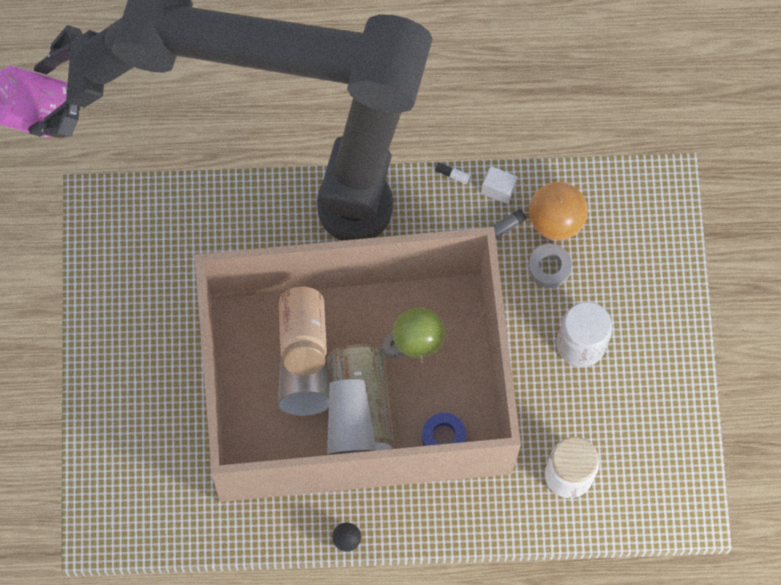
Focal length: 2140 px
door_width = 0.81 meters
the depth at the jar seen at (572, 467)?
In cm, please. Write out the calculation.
True span ≈ 6.3 cm
Opposite edges: (550, 457), (593, 477)
Span in the image = √((593 - 550)² + (477 - 457)²) = 47 px
Depth = focal length × true span / span in the image = 2140 × 6.3 / 47 = 286.9 cm
